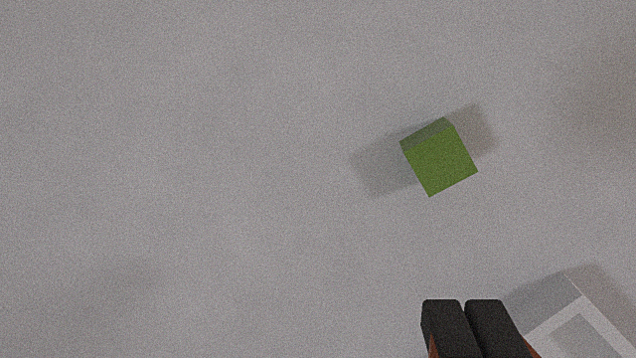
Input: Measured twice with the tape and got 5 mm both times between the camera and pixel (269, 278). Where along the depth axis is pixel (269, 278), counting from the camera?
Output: About 257 mm, going by the photo. Is 5 mm a typo?
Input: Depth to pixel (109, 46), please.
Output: Maybe 228 mm.
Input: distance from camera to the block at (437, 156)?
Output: Approximately 204 mm.
